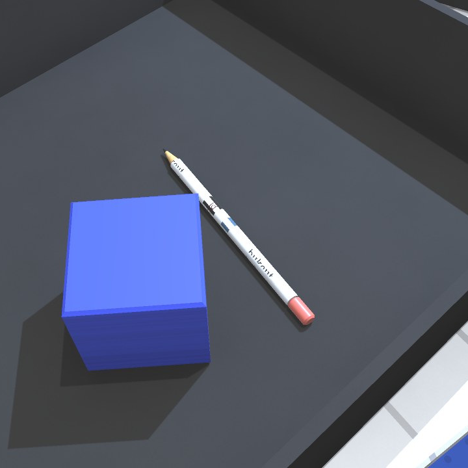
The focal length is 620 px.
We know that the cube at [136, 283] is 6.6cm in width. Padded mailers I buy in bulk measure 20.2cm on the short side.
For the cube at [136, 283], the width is 6.6cm.
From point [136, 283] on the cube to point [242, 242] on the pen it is 10cm.
